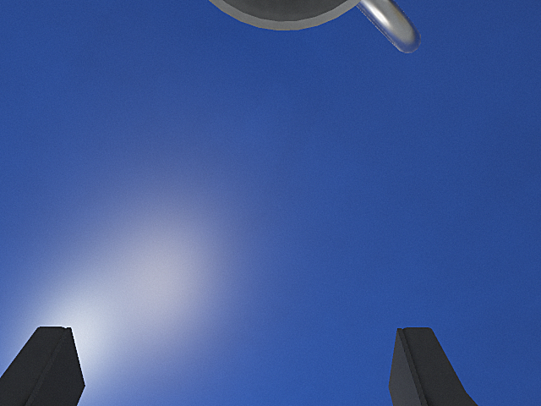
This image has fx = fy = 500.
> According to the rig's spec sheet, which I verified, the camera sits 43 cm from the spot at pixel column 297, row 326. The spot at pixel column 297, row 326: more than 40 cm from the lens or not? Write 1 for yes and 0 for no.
1
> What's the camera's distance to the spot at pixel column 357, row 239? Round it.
39 cm.
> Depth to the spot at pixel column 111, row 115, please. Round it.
35 cm.
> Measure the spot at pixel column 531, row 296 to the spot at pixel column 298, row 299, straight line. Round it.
19 cm.
